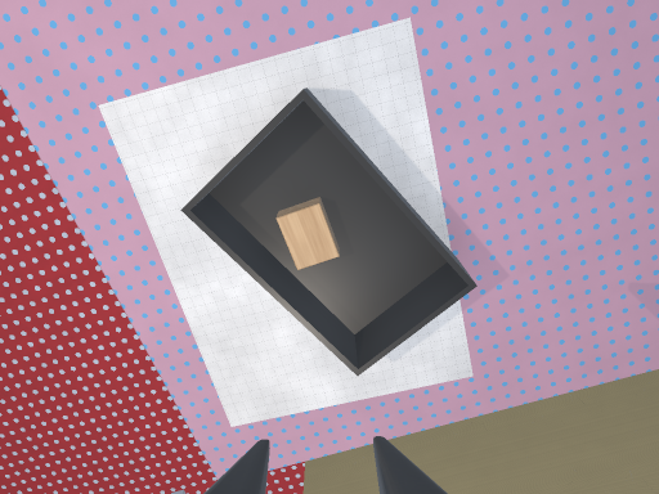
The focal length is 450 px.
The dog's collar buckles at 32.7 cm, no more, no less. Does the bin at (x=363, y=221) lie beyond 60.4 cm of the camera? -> no
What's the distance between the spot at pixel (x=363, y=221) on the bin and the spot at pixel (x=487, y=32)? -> roughly 17.2 cm
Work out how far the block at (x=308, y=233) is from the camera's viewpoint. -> roughly 36.7 cm
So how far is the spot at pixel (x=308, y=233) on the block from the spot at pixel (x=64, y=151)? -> roughly 21.1 cm
